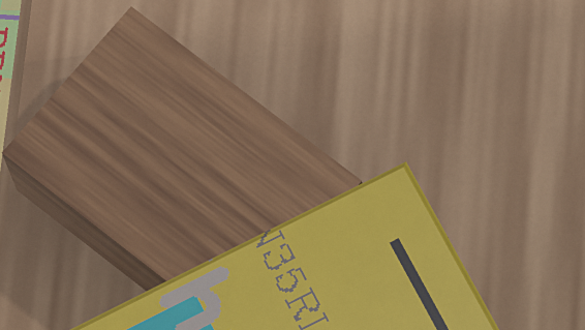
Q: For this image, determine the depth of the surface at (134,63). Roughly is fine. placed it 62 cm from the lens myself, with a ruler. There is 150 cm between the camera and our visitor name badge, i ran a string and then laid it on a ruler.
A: 62 cm
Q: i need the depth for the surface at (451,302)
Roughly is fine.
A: approx. 53 cm
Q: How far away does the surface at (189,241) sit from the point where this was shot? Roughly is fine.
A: approx. 61 cm
